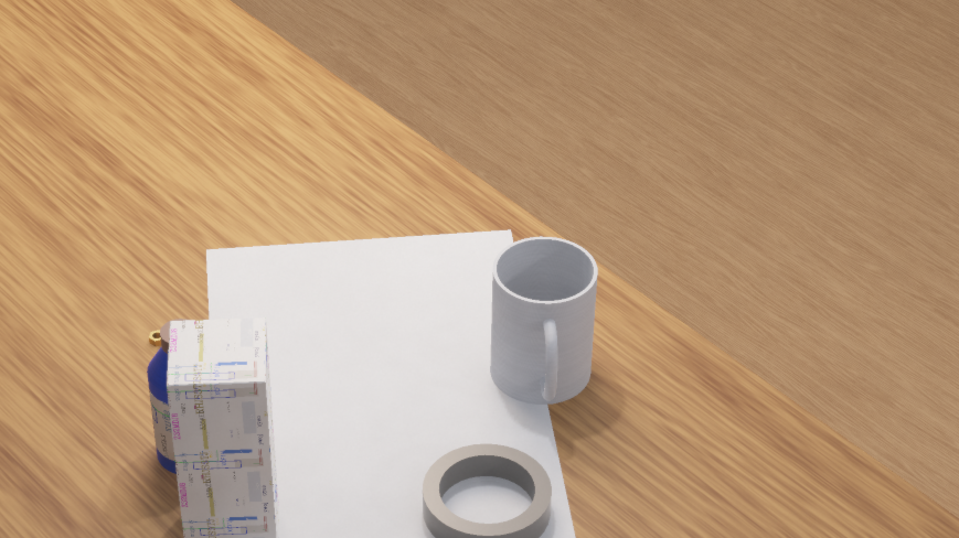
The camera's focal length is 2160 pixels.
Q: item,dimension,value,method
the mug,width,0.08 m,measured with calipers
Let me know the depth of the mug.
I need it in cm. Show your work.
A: True size ≈ 8.0 cm (as stated)
Edges: (491, 319), (592, 322)
Size in pixels = √((592 - 491)² + (322 - 319)²) = 101 px
Distance = focal length · true size / size in pixels = 2160 · 8.0 / 101 = 171.1 cm
